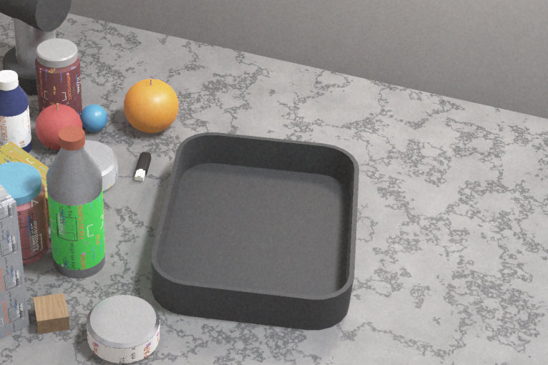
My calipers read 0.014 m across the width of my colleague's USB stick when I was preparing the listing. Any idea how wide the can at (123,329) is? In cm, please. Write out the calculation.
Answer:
Distance from the camera ≈ 128.5 cm
Edges: (86, 329), (159, 329)
Apparent size = 159 − 86 = 73 px
Focal length ≈ 1120 px
True size = distance from the camera × apparent size / focal length = 128.5 × 73 / 1120 = 8.4 cm
